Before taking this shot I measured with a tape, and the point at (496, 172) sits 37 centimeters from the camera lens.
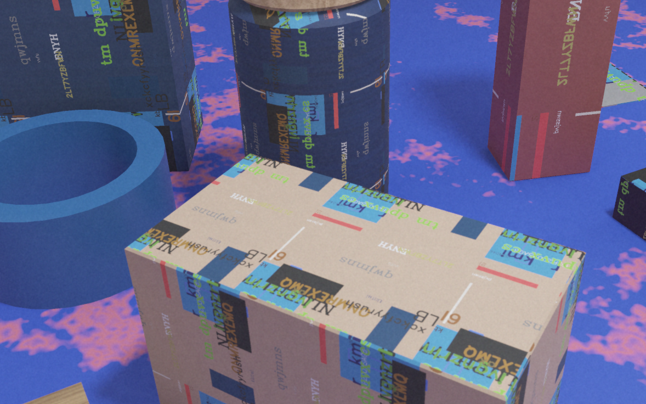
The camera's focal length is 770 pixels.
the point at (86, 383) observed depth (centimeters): 27
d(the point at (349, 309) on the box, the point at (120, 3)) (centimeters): 20
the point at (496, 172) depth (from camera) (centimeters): 37
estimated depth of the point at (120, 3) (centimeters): 33
